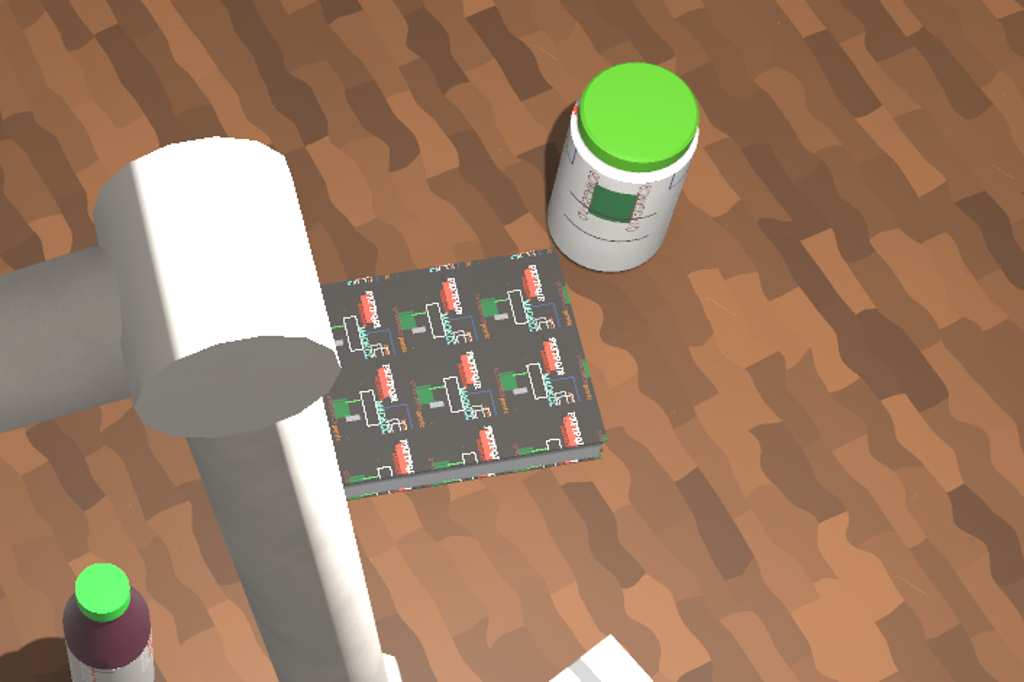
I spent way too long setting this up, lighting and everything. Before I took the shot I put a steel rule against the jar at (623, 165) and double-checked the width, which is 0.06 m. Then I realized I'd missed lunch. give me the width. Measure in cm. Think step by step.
Actual size ≈ 6.0 cm, as given
No estimate is needed, so the answer is 6.0 cm.
